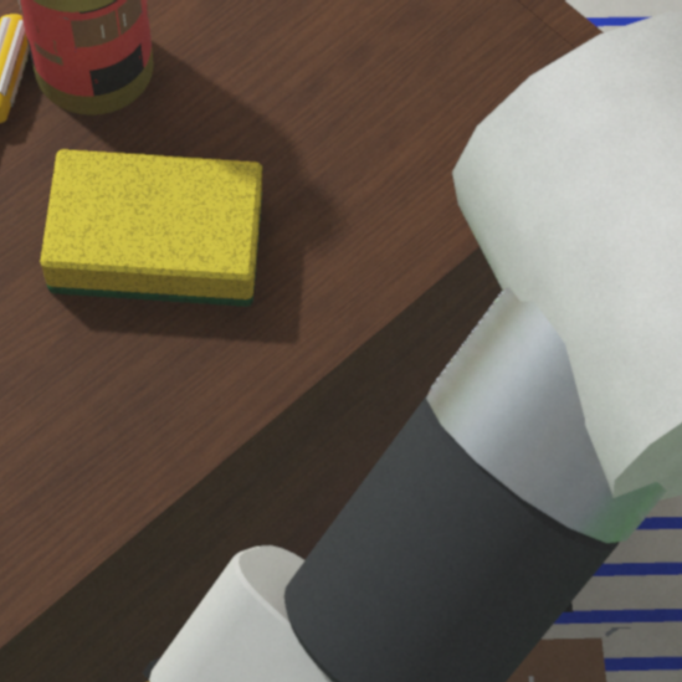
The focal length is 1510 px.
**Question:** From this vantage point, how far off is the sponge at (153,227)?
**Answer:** 65.5 centimetres

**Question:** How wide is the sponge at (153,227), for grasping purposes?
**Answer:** 6.4 centimetres

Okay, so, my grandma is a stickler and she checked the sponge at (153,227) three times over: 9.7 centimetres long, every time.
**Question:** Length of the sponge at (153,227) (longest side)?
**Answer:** 9.7 centimetres

